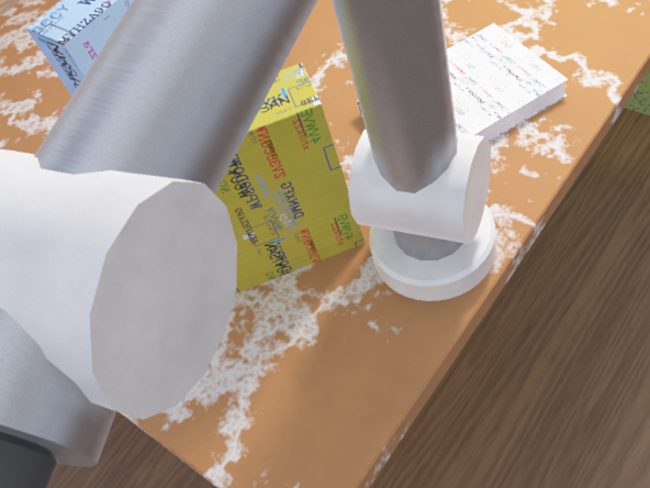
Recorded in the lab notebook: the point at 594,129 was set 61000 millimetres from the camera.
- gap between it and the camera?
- It looks closer to 787 millimetres, so I'd double-check that 61000 millimetres.
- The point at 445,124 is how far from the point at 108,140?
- 332 millimetres
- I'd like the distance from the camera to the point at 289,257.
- 748 millimetres
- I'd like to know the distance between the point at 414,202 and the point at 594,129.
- 294 millimetres
